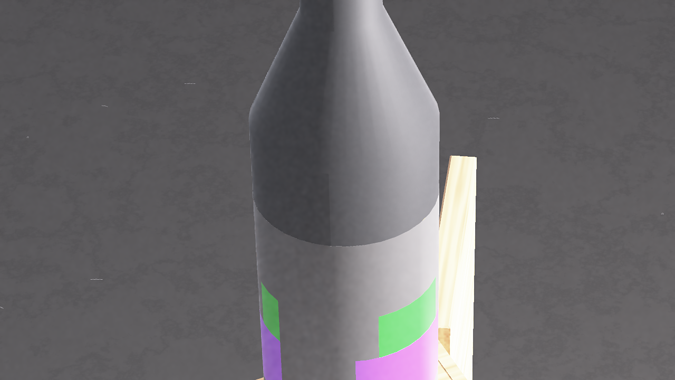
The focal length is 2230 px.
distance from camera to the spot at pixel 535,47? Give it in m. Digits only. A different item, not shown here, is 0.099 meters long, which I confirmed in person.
2.151
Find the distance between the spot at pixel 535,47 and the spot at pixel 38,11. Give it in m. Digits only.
0.496
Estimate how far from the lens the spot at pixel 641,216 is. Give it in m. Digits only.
1.943
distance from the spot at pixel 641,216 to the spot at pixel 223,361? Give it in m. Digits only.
0.4
